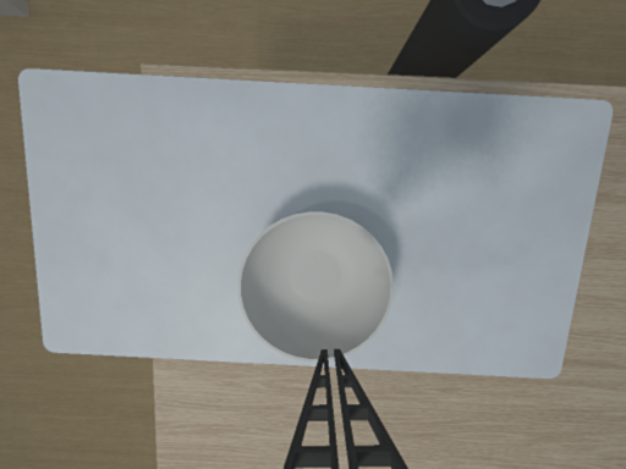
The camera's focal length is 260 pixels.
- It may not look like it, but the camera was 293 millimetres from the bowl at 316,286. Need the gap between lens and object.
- 293 millimetres.
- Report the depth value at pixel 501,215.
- About 285 millimetres.
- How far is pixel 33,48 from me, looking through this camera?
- About 1137 millimetres.
